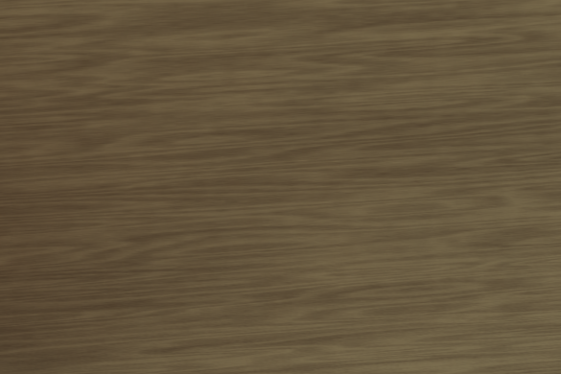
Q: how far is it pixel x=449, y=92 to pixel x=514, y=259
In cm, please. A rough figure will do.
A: They're about 15 cm apart.
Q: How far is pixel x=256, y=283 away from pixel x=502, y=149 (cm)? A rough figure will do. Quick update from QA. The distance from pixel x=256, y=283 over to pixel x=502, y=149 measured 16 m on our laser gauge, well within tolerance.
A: That 16 m doesn't fit this picture. I'd estimate 16 cm.
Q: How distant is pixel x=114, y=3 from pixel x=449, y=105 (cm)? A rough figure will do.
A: 17 cm or so.
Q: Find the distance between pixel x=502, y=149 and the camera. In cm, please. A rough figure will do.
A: I'd say 79 cm.
